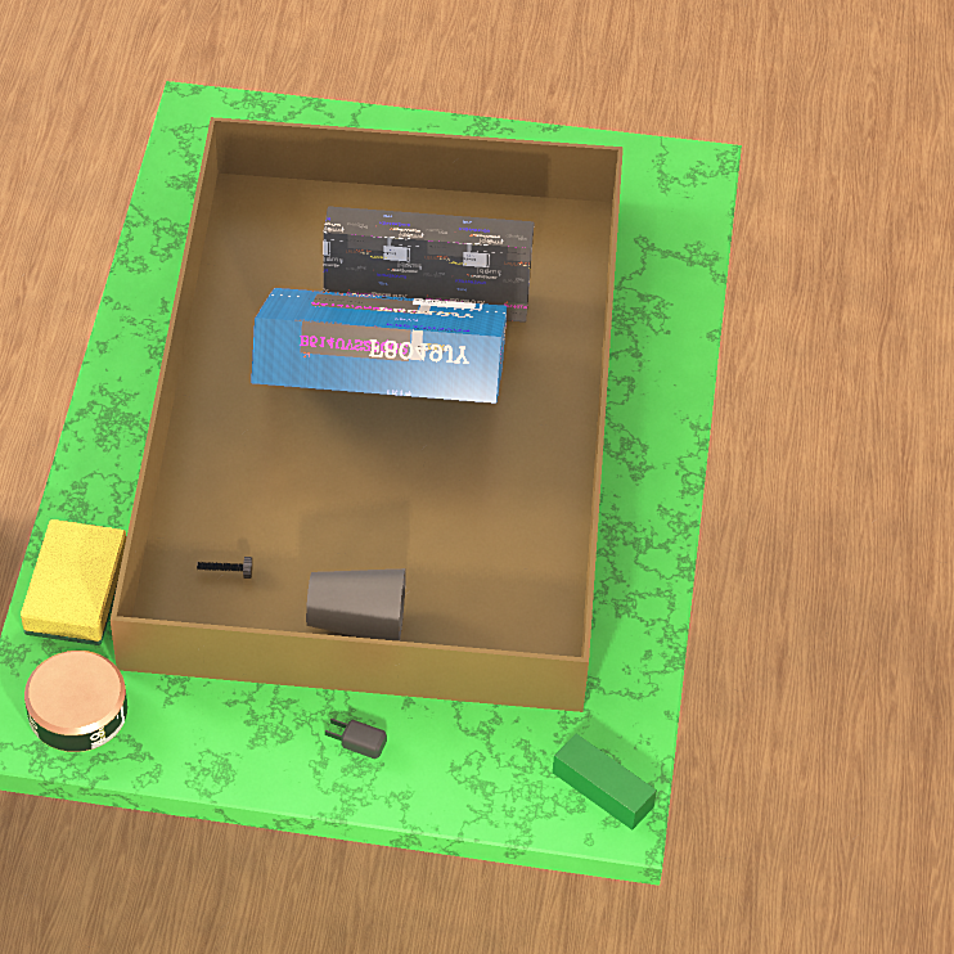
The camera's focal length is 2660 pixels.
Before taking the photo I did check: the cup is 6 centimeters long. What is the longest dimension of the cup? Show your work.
Real span ≈ 6.0 cm (your figure)
So the length is 6.0 cm.
